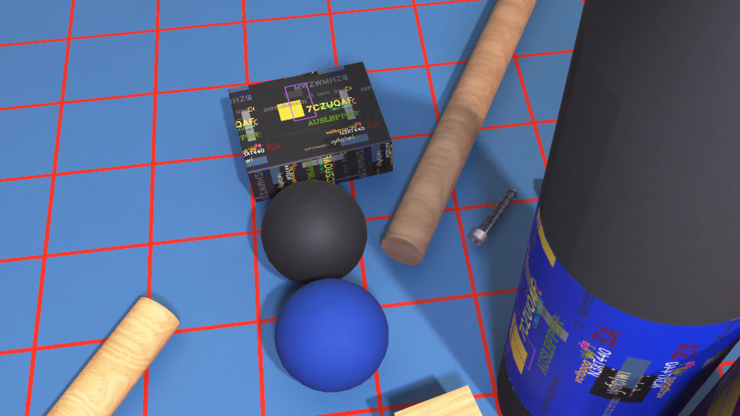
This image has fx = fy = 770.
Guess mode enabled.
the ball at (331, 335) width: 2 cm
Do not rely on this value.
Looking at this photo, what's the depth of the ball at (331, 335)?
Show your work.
Physical size: about 5.4 cm
Endpoints: (275, 335), (388, 335)
Apparent size = 388 - 275 = 113 px
Distance = focal length * physical size / apparent size = 770 * 5.4 / 113 = 36.8 cm
